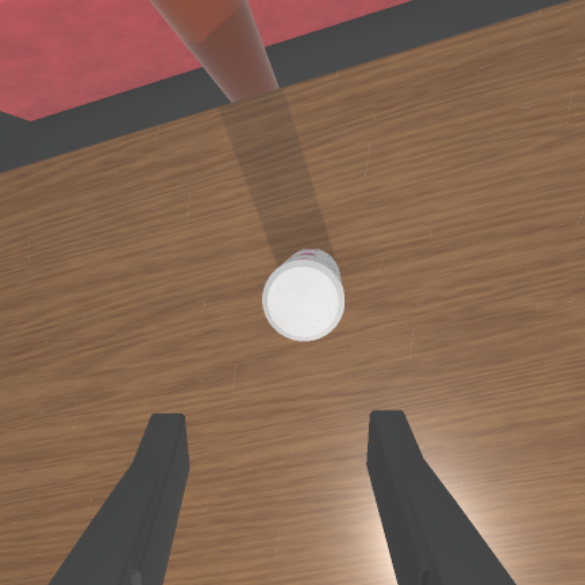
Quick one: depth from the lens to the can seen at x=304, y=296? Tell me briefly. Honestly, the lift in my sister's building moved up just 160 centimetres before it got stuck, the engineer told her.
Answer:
Somewhere near 27.5 centimetres.
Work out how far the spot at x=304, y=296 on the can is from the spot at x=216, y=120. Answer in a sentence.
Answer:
I'd say 21.5 centimetres.
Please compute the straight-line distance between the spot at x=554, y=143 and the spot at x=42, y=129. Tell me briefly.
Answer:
Roughly 120.9 centimetres in a straight line.
